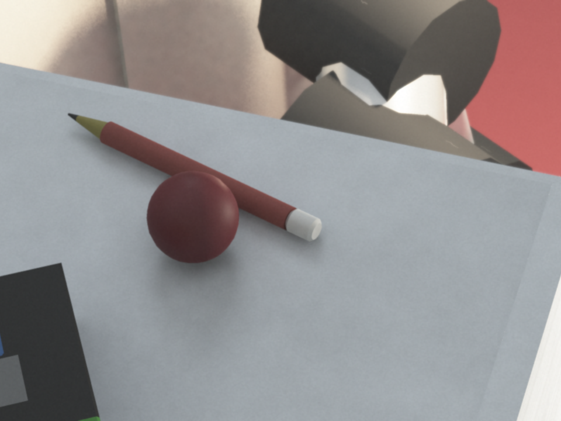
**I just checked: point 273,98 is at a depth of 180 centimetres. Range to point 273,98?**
180 centimetres

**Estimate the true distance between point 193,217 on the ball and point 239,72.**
approximately 95.9 centimetres

